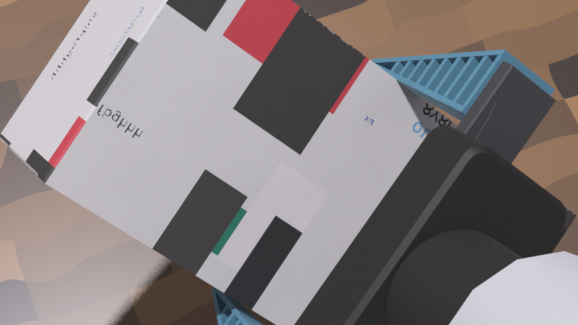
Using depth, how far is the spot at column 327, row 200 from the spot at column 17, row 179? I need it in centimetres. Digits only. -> 21
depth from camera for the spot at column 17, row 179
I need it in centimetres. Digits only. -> 66.7
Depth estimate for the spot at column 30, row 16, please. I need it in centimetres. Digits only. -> 69.7
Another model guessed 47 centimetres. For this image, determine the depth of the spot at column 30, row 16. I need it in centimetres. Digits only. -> 69.7
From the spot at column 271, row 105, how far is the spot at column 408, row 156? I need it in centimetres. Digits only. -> 5.4
